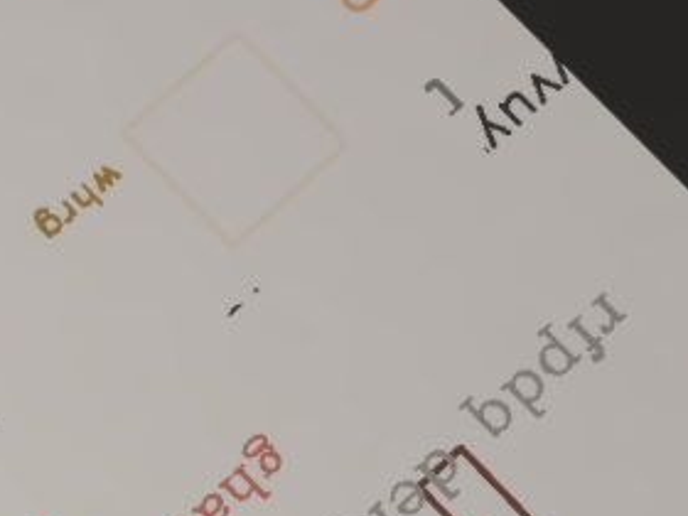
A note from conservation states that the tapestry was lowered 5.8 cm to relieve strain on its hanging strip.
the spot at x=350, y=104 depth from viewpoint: 43.3 cm
